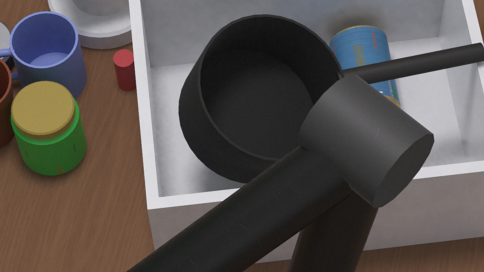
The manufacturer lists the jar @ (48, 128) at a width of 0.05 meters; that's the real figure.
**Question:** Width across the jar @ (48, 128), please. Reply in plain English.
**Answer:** 0.05 meters

